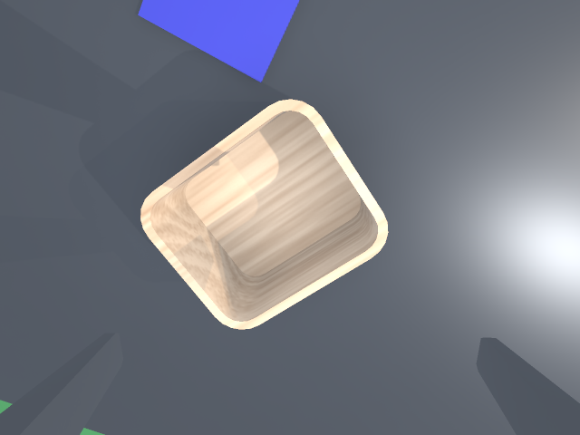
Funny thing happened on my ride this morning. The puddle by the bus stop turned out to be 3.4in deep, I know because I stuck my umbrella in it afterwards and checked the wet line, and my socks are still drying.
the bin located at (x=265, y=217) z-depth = 8in
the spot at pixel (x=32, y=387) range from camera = 9.8in
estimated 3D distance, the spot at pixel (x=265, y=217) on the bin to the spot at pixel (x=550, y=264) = 6.6in
